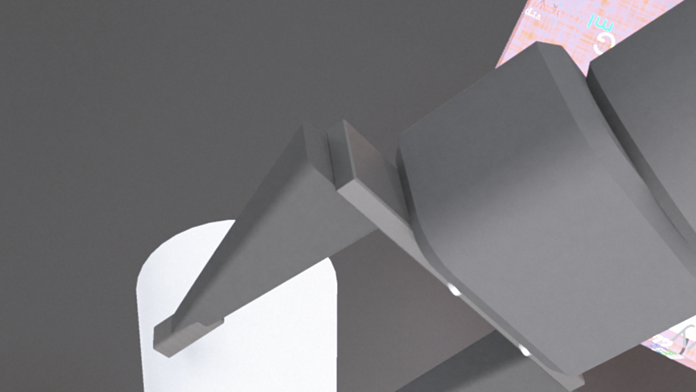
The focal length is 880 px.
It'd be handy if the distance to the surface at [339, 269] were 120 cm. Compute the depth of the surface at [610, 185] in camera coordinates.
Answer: 19 cm
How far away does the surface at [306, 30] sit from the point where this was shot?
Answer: 160.9 cm
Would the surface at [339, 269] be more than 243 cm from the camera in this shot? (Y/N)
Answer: N
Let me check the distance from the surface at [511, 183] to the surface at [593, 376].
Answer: 138.1 cm
